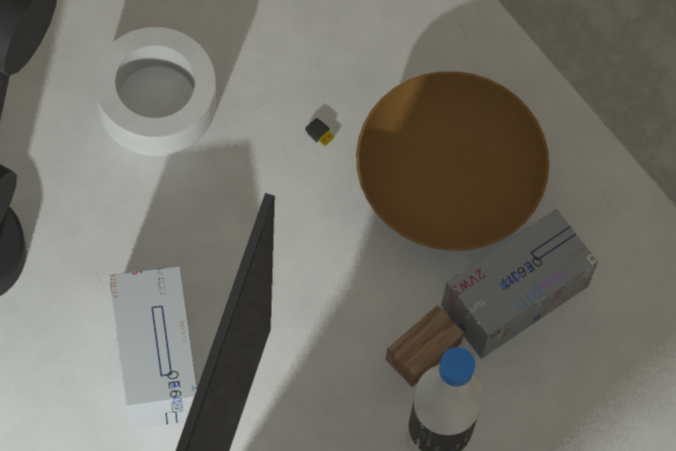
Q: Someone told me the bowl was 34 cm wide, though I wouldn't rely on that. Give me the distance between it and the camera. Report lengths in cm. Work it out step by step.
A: True size ≈ 18.6 cm
Edge pixels: (356, 161), (548, 161)
Size in the image = 548 − 356 = 192 px
Focal length ≈ 2410 px
Distance = focal length × true size ÷ size in the image = 2410 × 18.6 ÷ 192 = 233.5 cm
